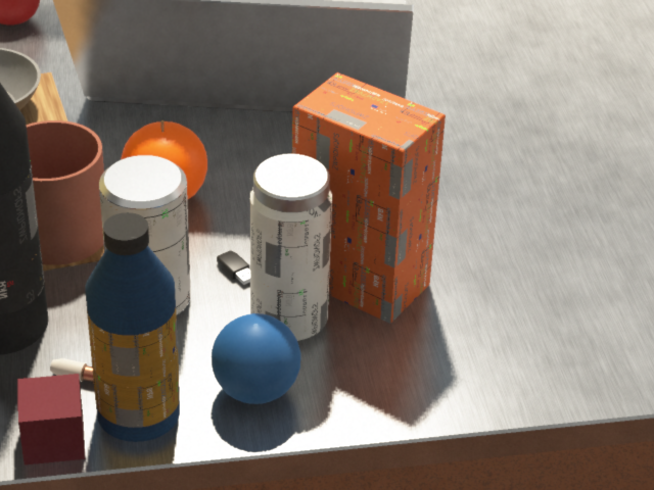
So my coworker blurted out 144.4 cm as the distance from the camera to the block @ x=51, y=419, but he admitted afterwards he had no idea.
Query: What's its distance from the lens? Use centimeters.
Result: 106.3 cm
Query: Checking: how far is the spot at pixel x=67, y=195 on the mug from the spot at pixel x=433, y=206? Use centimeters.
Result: 29.1 cm
